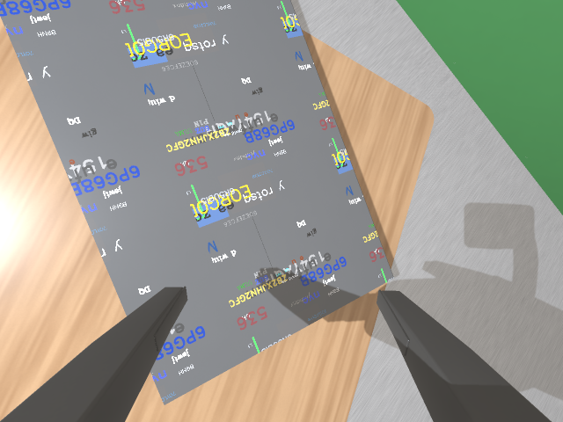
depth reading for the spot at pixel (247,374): 15 cm
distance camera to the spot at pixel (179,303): 9 cm
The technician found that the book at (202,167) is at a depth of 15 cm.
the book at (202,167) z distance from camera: 15 cm
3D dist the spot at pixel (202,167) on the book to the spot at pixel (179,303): 8 cm
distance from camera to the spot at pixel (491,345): 22 cm
